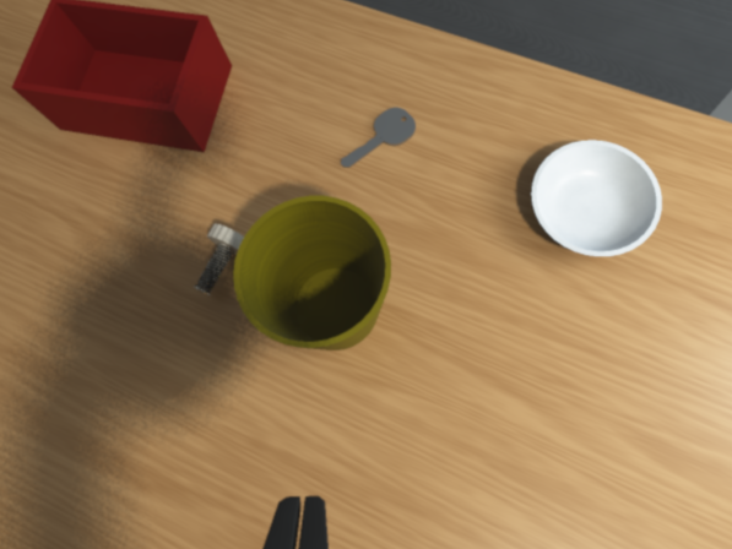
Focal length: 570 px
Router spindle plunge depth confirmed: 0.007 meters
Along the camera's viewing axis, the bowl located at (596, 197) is 0.373 meters out.
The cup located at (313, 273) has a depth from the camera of 0.373 meters.
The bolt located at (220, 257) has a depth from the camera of 0.368 meters.
